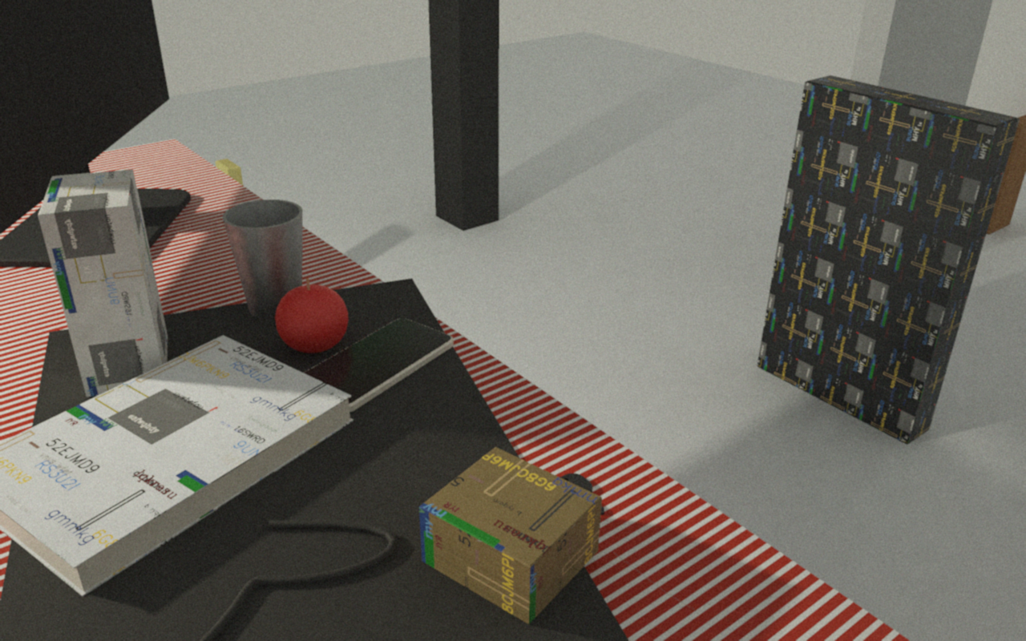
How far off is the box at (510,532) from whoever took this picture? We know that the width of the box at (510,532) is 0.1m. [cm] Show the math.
Real span ≈ 10.0 cm (your figure)
Opposite edges: (442, 488), (579, 569)
Span in pixels = √((579 - 442)² + (569 - 488)²) = 159 px
Focal length ≈ 890 px
Depth = focal length · real span / span in pixels = 890 · 10.0 / 159 = 56.0 cm
